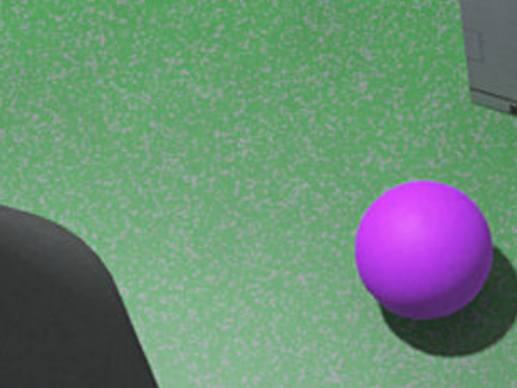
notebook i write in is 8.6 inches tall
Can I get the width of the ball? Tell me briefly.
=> I'd say 1.6 inches.
